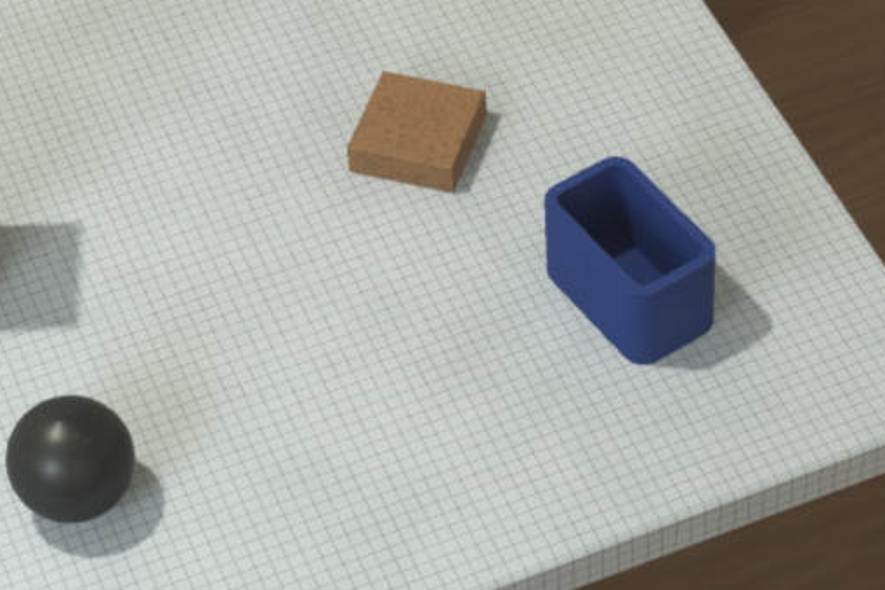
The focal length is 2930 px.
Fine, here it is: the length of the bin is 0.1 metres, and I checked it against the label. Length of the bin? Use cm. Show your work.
Real size = 10.0 cm (your figure)
So the length is 10.0 cm.
